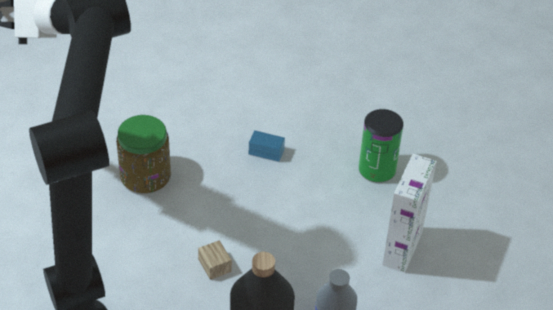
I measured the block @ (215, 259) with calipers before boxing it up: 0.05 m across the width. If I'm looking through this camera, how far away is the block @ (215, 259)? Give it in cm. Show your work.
True size = 5.0 cm (given)
Edges: (201, 264), (228, 254)
Apparent size = √((228 − 201)² + (264 − 254)²) = 29 px
Focal length ≈ 1140 px
Depth = focal length × true size ÷ apparent size = 1140 × 5.0 ÷ 29 = 196.6 cm
